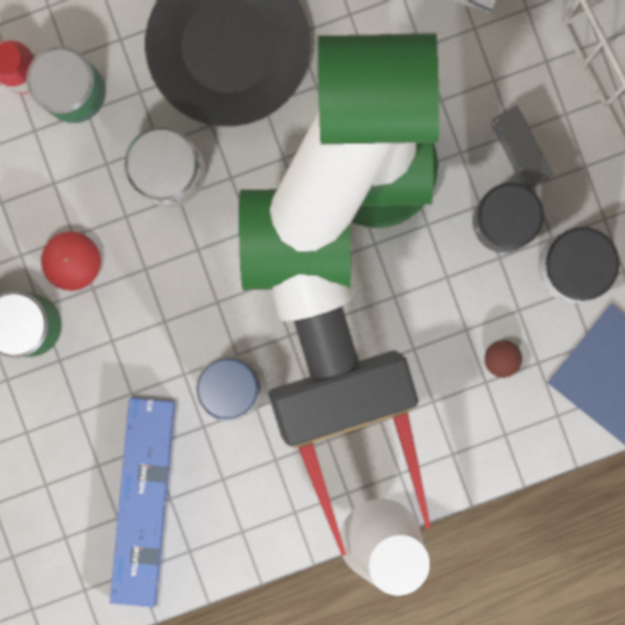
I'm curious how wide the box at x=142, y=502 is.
approx. 0.05m

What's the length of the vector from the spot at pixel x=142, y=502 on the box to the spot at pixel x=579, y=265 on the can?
approx. 0.51m

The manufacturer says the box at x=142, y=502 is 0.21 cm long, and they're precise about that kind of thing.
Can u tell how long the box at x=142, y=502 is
0.21 cm can't be right. It looks like about 0.21m.

